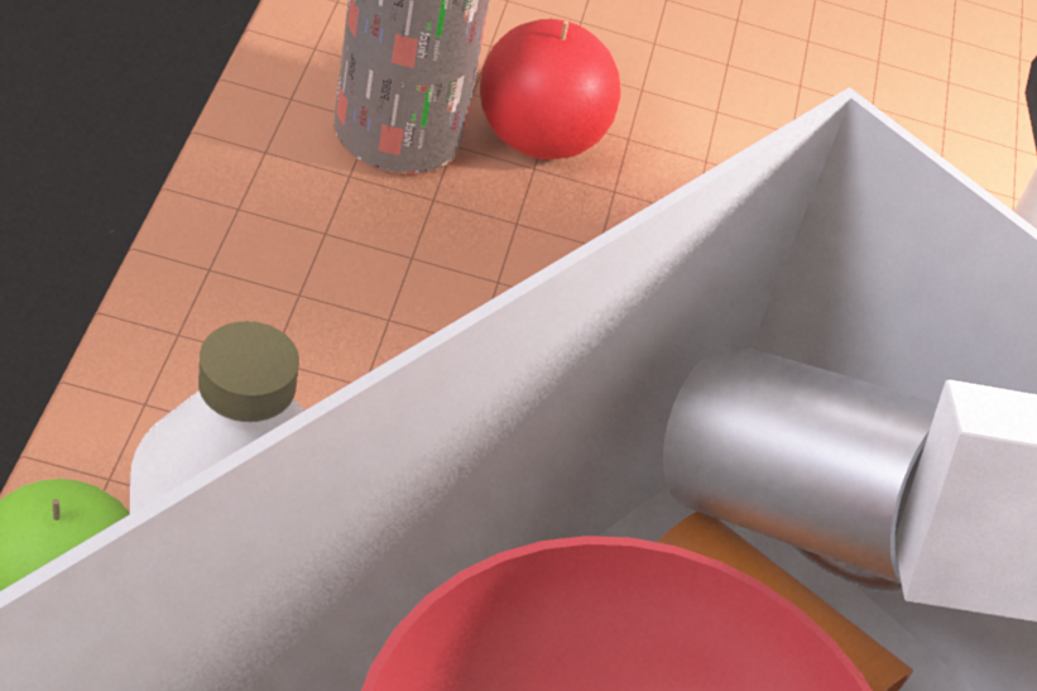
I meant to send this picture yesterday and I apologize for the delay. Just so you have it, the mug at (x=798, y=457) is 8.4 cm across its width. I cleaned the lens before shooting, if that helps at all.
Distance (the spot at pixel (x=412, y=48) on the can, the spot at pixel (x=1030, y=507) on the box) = 52 cm
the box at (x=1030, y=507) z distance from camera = 78.1 cm
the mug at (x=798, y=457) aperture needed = 8.4 cm
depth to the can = 110.4 cm
